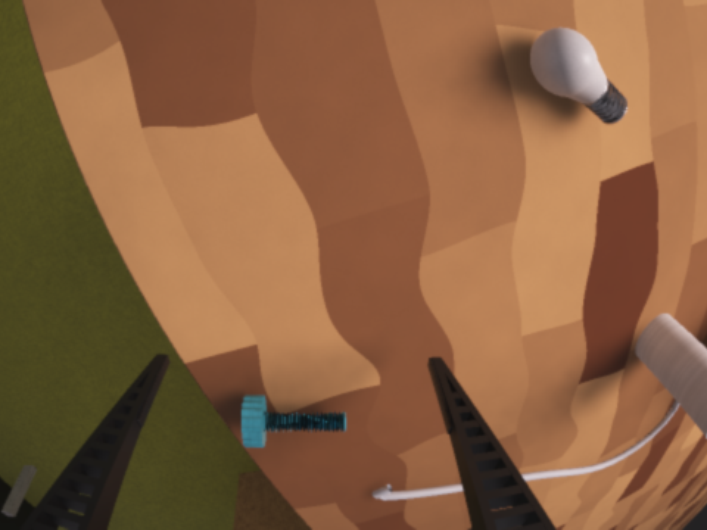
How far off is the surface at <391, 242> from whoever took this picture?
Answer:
~5.4 in.
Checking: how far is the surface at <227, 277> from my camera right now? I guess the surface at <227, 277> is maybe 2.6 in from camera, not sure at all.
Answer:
~5.4 in.
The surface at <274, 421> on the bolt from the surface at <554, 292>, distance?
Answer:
~5.4 in.
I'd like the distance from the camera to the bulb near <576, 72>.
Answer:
~3.7 in.
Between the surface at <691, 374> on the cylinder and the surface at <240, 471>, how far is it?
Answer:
~59.7 in.
